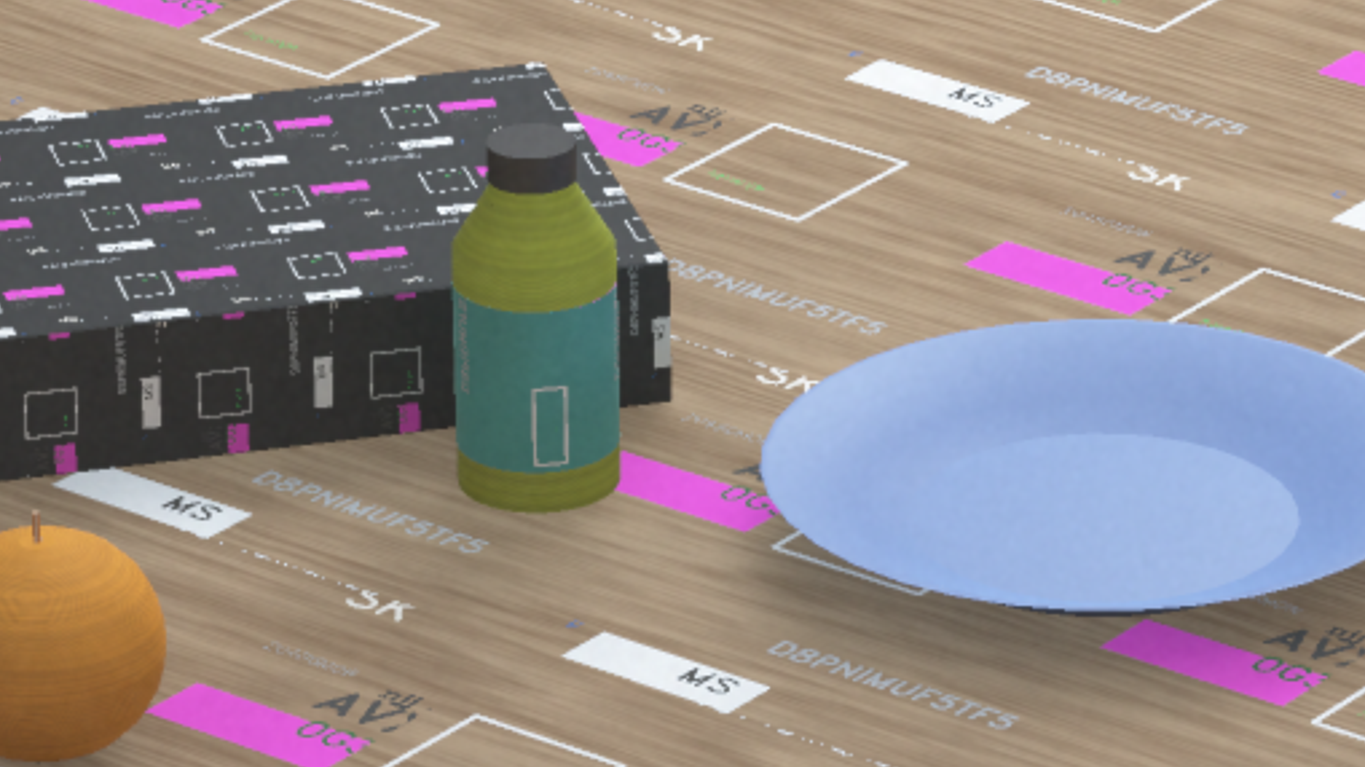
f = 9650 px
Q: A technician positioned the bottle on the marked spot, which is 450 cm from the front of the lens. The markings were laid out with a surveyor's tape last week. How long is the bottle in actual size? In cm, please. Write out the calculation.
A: Depth ≈ 450.0 cm (given)
Endpoints: (530, 124), (540, 510)
Apparent size = √((540 - 530)² + (510 - 124)²) = 386 px
Physical size = depth × apparent size / focal length = 450.0 × 386 / 9650 = 18.0 cm
